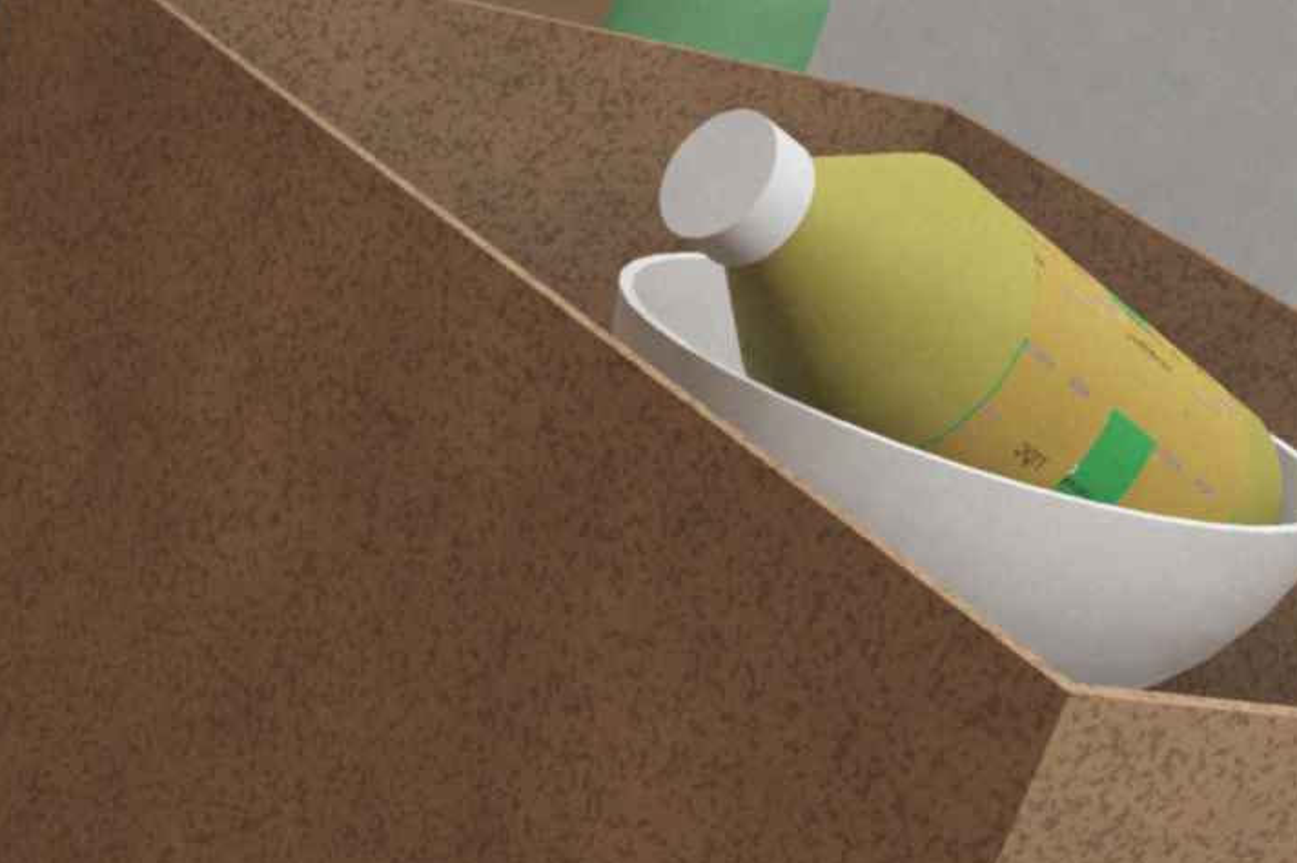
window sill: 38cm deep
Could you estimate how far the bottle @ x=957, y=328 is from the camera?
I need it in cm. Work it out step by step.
Actual size ≈ 5.3 cm
Endpoints: (929, 453), (1020, 218)
Apparent size = √((1020 − 929)² + (453 − 218)²) = 252 px
Focal length ≈ 3800 px
Distance = focal length × actual size ÷ apparent size = 3800 × 5.3 ÷ 252 = 79.9 cm
